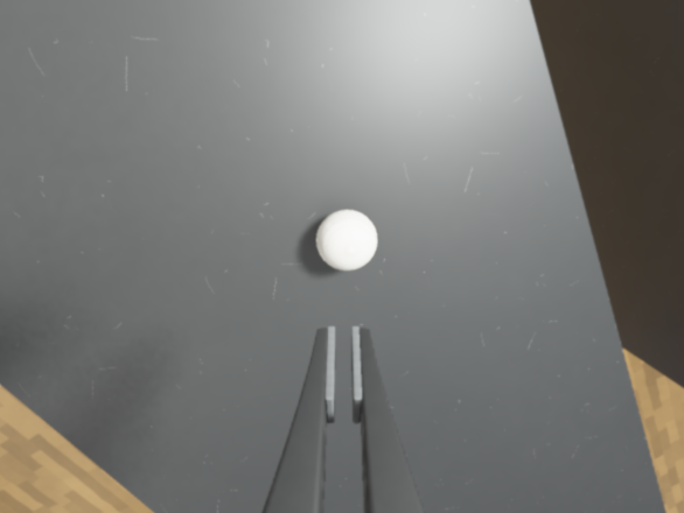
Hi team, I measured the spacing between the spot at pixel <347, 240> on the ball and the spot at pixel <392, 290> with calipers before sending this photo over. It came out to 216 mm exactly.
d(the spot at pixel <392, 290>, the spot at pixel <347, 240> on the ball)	216 mm
